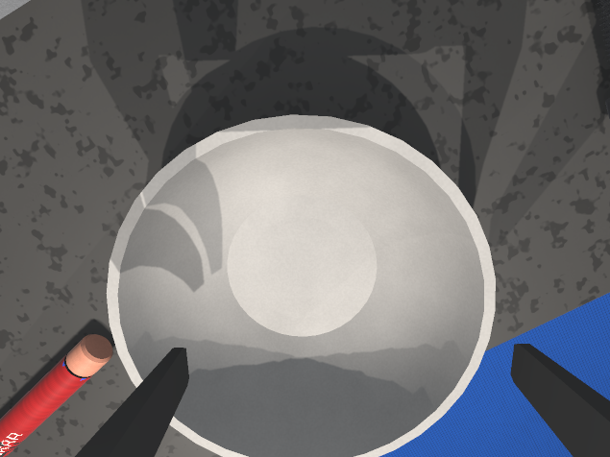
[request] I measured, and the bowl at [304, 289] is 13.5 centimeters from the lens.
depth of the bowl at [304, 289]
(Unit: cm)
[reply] 13.5 centimeters
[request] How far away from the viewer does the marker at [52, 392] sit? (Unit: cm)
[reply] 13.5 centimeters
